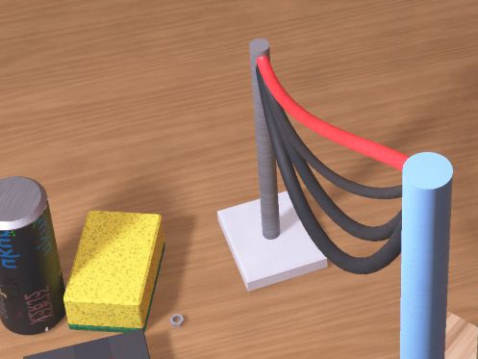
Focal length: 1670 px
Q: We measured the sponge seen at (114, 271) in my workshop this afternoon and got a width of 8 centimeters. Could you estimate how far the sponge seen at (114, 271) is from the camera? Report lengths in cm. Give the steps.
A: Real size = 8.0 cm (as stated)
Edges: (74, 262), (156, 281)
Apparent size = √((156 − 74)² + (281 − 262)²) = 84 px
Distance = focal length × real size ÷ apparent size = 1670 × 8.0 ÷ 84 = 159.0 cm
